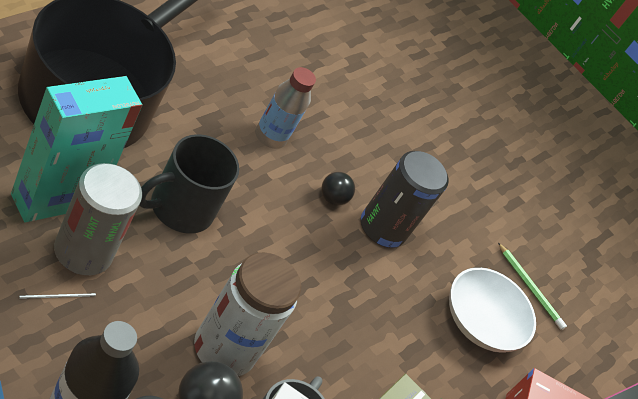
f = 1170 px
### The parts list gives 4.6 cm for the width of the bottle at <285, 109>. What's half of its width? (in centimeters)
2.3 cm

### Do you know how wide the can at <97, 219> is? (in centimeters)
6.8 cm

